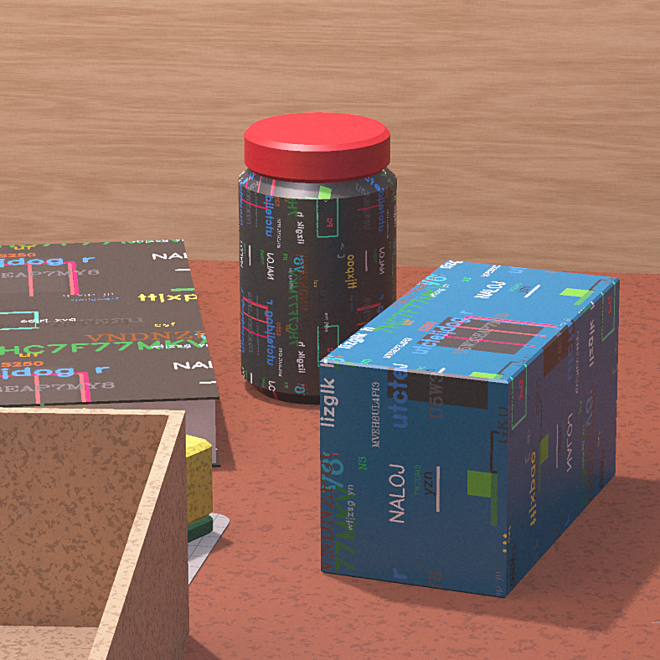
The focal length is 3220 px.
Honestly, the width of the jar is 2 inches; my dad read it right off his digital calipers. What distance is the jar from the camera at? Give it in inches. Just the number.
40.5

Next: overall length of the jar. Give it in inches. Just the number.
3.8

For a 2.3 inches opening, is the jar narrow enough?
Yes.

